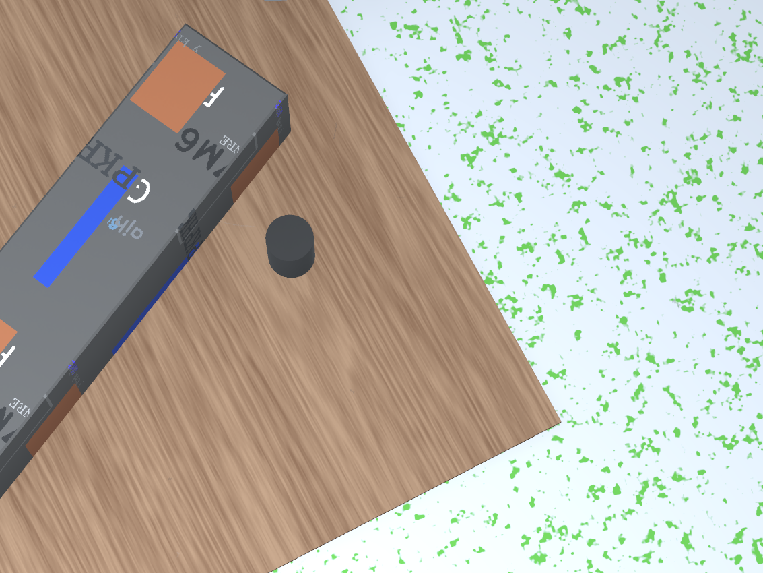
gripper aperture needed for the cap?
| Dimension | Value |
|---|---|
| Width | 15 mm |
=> 15 mm
